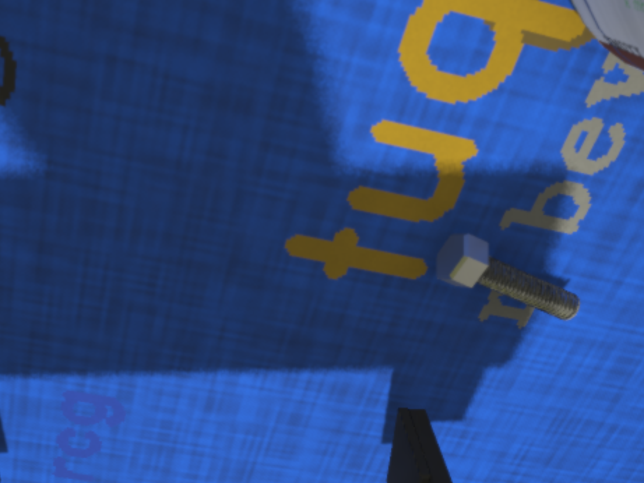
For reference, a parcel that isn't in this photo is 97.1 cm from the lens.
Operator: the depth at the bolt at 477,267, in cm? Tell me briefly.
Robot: About 12.6 cm.
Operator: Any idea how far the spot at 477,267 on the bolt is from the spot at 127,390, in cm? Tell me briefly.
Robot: About 7.9 cm, straight-line.
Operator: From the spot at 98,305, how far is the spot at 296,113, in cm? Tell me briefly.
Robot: I'd say 5.6 cm.
